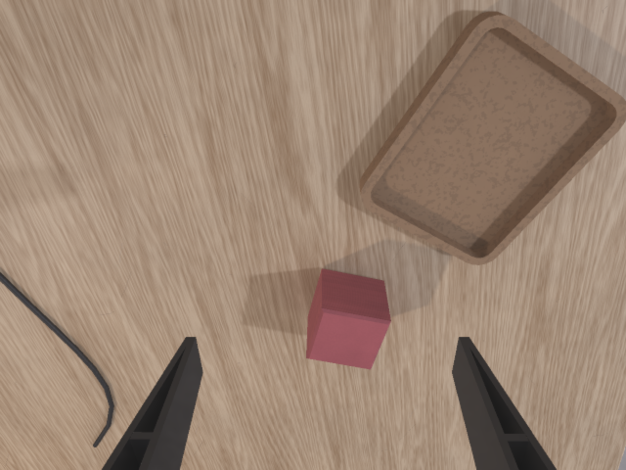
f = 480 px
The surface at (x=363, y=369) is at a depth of 308 mm.
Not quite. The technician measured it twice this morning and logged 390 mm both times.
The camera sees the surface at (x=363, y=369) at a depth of 390 mm.
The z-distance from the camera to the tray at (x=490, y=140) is 280 mm.
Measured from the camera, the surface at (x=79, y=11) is 251 mm away.
